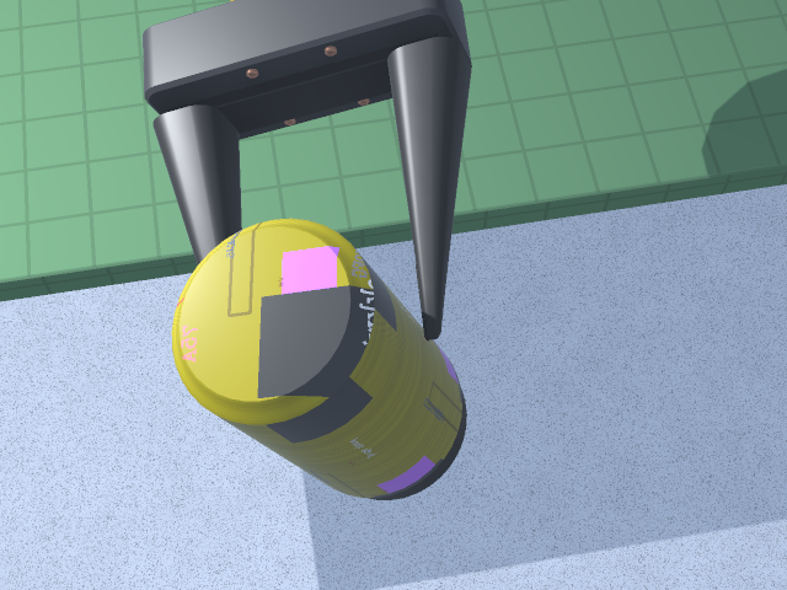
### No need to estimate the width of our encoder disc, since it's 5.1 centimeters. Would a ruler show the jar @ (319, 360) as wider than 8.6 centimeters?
no

